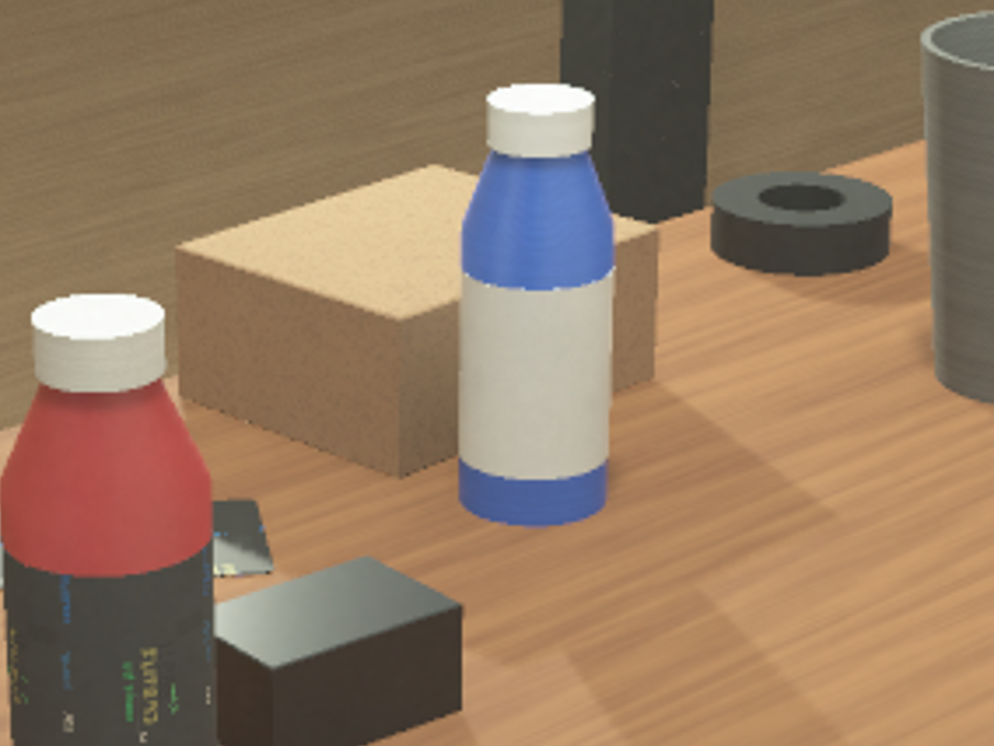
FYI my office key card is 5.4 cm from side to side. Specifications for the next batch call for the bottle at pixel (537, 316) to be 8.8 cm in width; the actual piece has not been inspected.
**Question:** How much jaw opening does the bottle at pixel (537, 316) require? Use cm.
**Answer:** about 4.3 cm

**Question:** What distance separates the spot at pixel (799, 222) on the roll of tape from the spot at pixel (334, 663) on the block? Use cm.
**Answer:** about 40.7 cm

